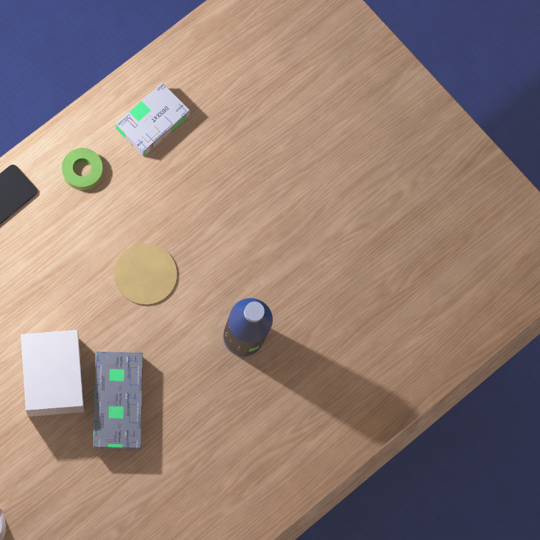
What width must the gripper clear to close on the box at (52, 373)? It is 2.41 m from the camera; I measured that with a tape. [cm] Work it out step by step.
Depth = 241.0 cm (given)
Edge pixels: (23, 375), (80, 371)
Apparent size = √((80 − 23)² + (375 − 371)²) = 57 px
Focal length ≈ 1480 px
True size = depth × apparent size ÷ focal length = 241.0 × 57 ÷ 1480 = 9.3 cm
